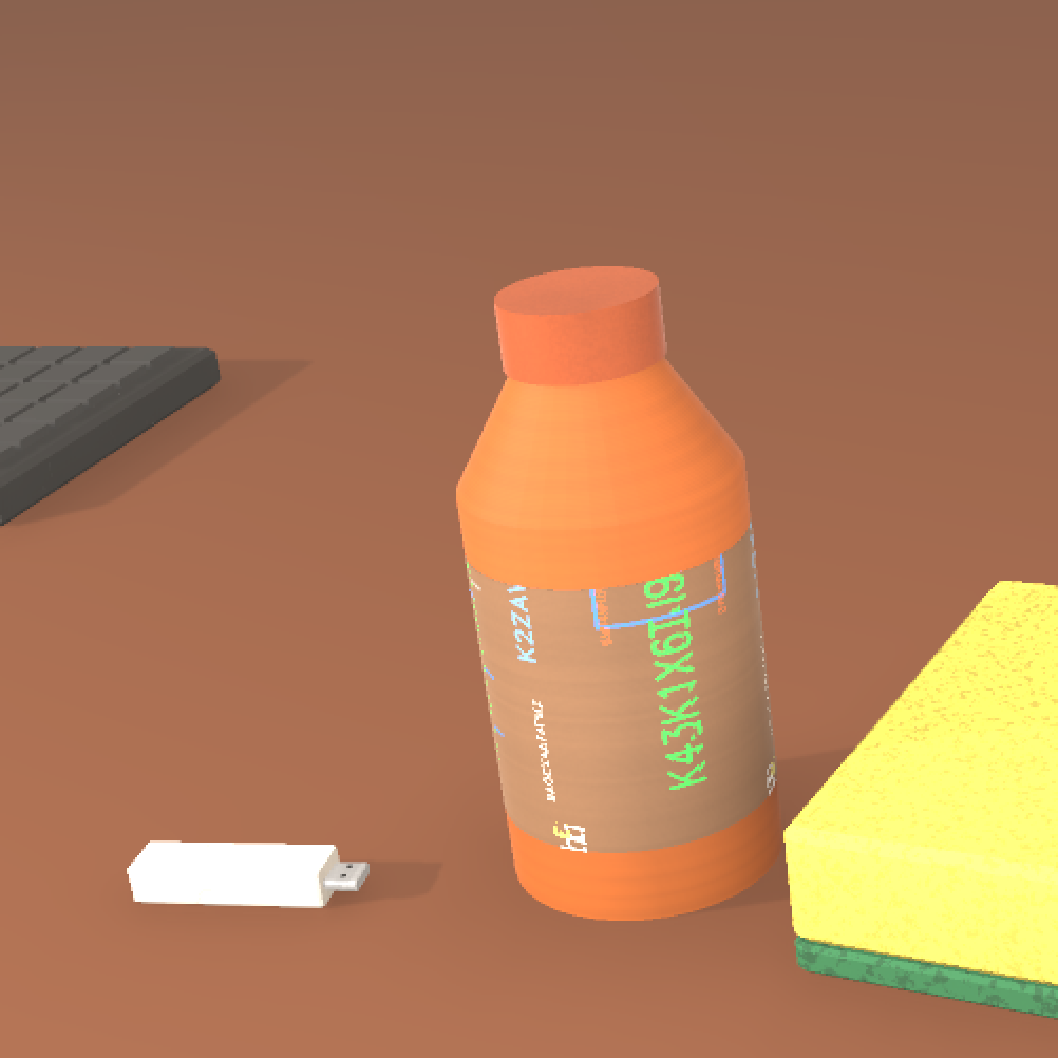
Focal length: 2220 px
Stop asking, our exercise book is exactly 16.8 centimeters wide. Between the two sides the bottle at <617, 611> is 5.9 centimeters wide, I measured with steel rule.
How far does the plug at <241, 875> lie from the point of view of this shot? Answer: 49.3 centimeters
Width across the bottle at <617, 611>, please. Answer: 5.9 centimeters
